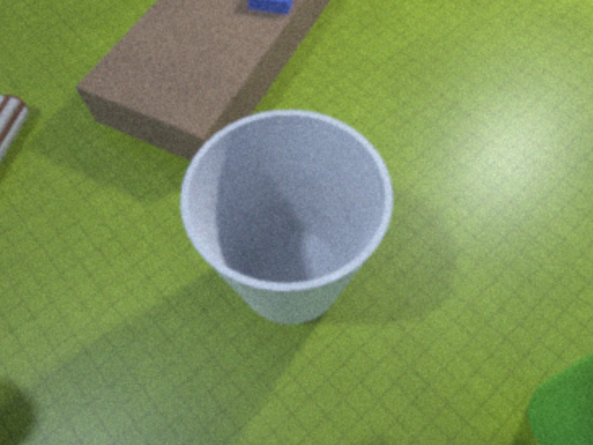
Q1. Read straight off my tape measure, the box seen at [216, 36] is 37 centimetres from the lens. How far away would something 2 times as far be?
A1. 74 centimetres

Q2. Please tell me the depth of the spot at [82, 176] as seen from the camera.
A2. 35.5 centimetres

